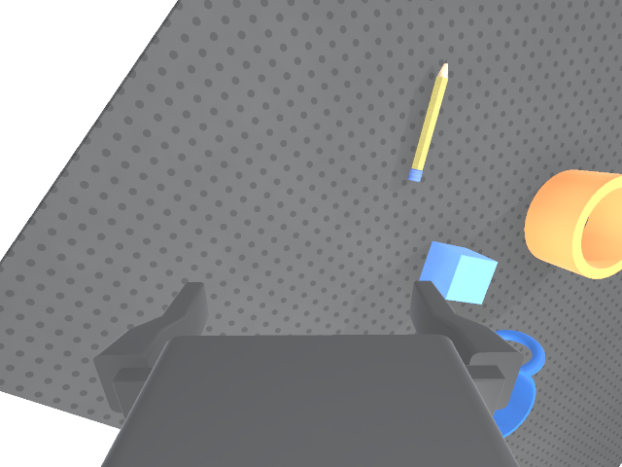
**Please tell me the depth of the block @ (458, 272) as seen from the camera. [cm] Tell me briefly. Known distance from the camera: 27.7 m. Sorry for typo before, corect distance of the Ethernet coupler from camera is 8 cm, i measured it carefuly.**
Roughly 27.7 cm. The 27.7 m figure must have the wrong number or unit.

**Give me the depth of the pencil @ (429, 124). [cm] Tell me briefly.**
The pencil @ (429, 124) sits about 26.8 cm away.

